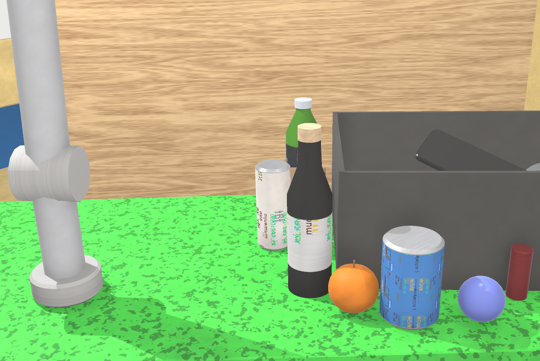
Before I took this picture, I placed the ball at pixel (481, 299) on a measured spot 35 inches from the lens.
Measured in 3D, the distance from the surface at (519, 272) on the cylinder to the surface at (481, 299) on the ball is 4.1 inches.
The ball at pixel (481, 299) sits 35 inches from the camera.
